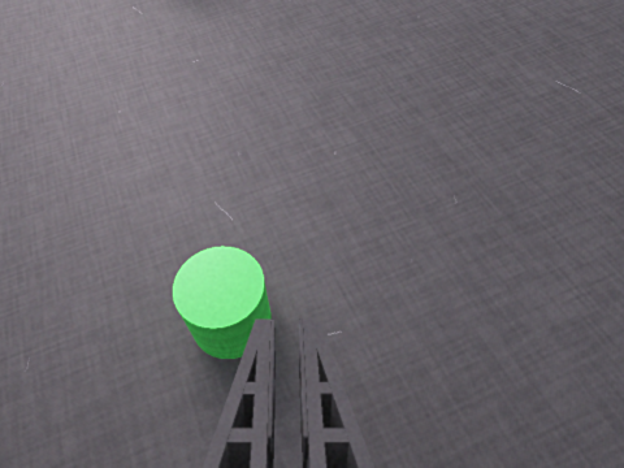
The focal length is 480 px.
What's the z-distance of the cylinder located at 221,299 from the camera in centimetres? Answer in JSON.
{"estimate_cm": 14.4}
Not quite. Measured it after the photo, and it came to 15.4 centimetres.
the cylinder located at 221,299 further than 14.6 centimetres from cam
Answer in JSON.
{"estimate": true}
